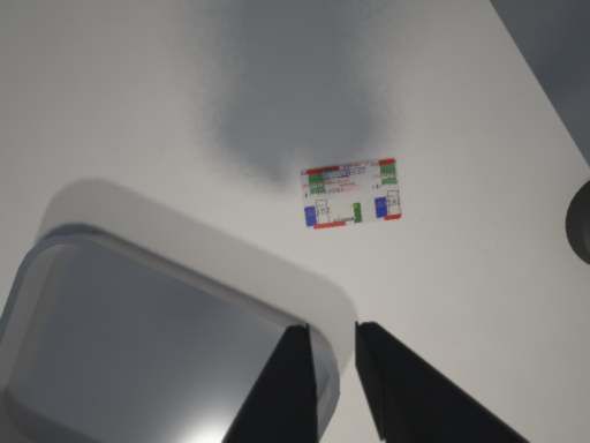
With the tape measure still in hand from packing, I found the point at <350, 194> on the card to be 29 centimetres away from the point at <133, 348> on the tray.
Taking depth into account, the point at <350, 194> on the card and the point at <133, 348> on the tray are 29 centimetres apart.
